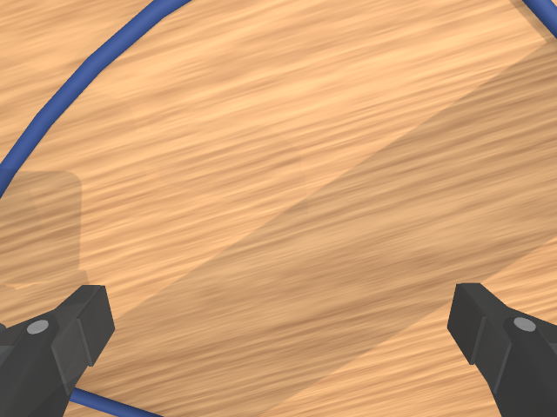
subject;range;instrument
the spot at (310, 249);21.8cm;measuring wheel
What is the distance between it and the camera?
21.8cm.
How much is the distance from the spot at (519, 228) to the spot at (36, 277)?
Roughly 29.6cm.
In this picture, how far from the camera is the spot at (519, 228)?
Roughly 22.2cm.
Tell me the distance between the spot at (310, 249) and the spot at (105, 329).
Roughly 11.8cm.
